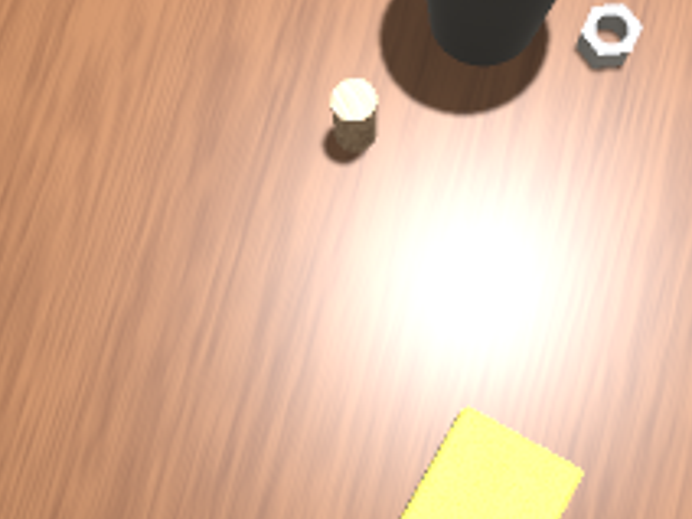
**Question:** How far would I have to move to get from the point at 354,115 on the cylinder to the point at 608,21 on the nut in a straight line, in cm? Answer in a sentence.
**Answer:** Going straight from the point at 354,115 on the cylinder to the point at 608,21 on the nut covers 14.2 centimetres.

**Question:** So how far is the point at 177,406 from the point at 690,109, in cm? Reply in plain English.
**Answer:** Straight-line distance, the point at 177,406 to the point at 690,109: 29.1 centimetres.

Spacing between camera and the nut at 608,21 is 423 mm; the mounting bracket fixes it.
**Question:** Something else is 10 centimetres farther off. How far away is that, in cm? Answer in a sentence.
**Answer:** It works out to 52.3 centimetres.

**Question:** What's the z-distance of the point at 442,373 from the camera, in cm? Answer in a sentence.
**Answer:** The camera depth at the point at 442,373 is 38.7 centimetres.

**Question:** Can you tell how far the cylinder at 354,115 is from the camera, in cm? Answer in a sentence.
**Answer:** The cylinder at 354,115 is at a depth of 38.6 centimetres.

